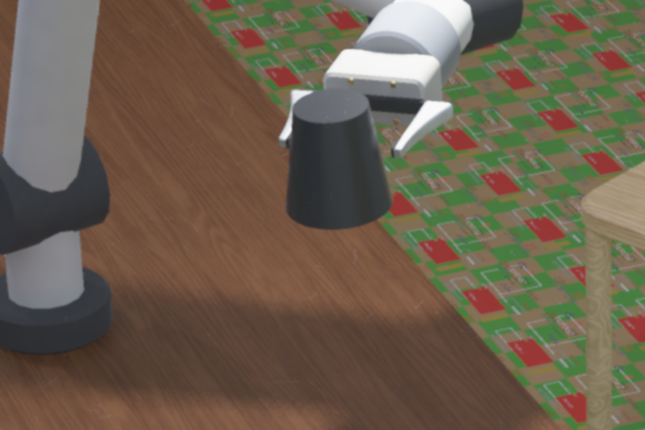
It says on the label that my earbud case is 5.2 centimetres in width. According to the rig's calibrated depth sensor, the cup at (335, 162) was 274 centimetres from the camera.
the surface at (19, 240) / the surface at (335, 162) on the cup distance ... 53 centimetres
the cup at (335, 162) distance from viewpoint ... 274 centimetres
